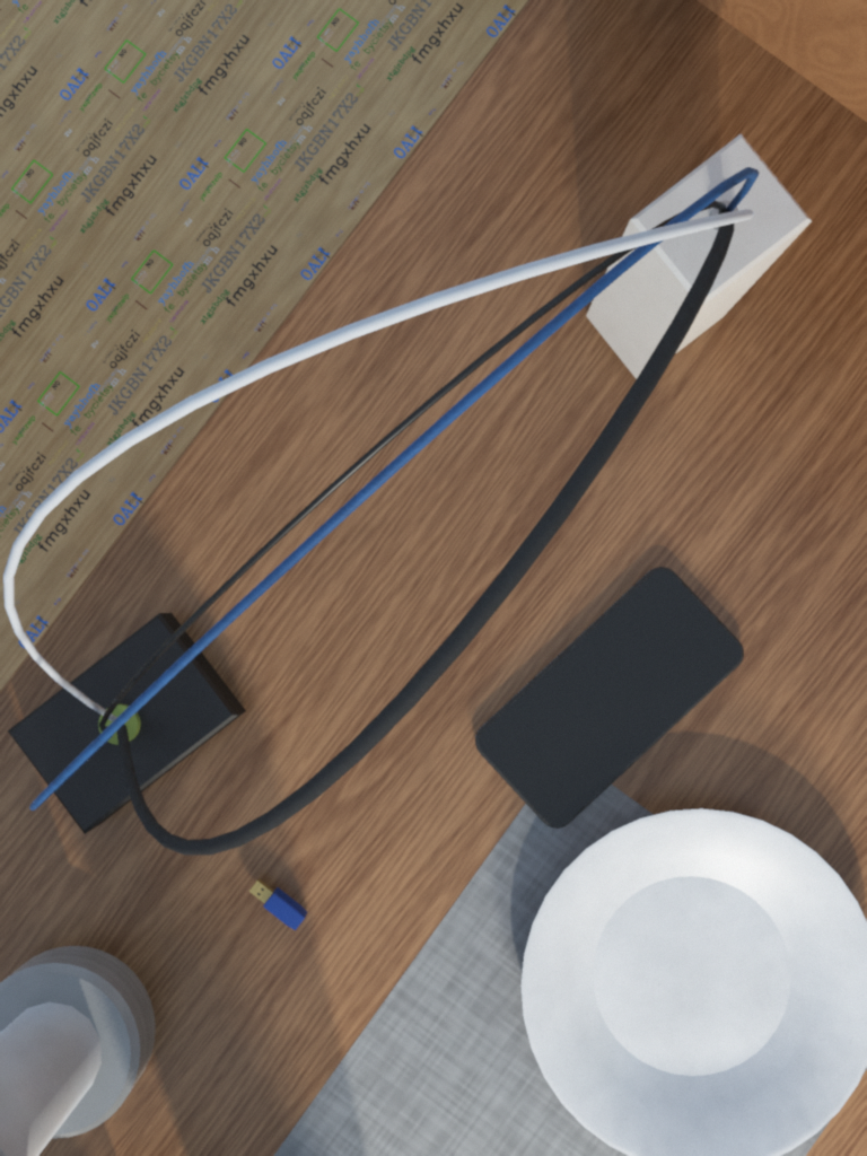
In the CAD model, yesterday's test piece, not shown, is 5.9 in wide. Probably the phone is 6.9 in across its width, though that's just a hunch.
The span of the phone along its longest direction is 6.2 in.
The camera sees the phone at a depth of 21.6 in.
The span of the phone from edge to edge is 3 in.
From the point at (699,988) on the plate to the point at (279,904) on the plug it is 10 in.
